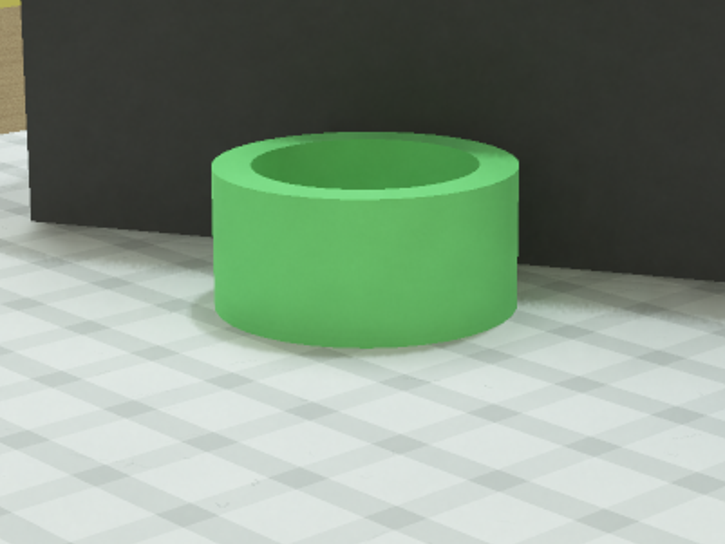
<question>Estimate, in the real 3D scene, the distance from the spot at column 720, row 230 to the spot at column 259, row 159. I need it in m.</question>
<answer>0.159 metres</answer>
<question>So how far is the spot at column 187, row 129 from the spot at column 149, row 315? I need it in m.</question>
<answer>0.105 metres</answer>
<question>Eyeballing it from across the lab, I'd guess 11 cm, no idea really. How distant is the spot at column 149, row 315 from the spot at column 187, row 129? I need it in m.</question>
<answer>0.105 metres</answer>
